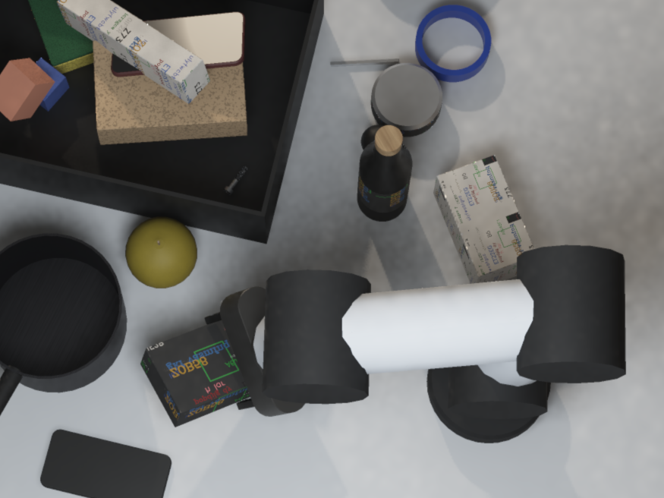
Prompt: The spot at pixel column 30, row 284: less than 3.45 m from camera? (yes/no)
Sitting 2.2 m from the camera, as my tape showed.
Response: yes

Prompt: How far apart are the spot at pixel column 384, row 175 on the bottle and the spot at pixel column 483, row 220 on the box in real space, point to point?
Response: 0.13 m

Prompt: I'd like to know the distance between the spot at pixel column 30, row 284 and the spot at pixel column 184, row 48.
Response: 0.31 m

